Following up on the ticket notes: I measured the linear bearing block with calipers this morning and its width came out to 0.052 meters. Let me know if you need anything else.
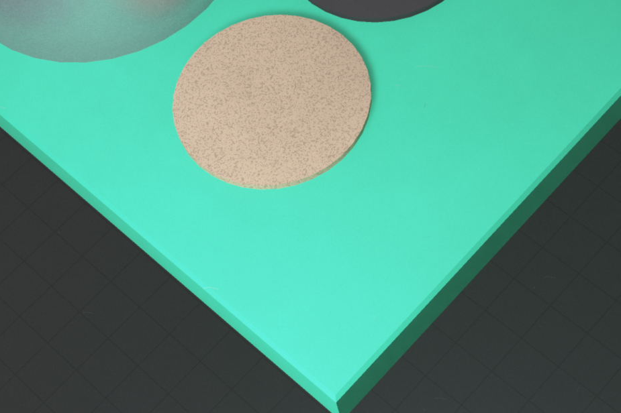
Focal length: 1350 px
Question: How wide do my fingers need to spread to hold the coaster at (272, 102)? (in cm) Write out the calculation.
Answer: Depth: about 67.3 cm
Opposite edges: (174, 121), (370, 82)
Size in pixels = sqrt((370 - 174)^2 + (121 - 82)^2) = 200 px
Physical size = depth * size in pixels / focal length = 67.3 * 200 / 1350 = 10.0 cm
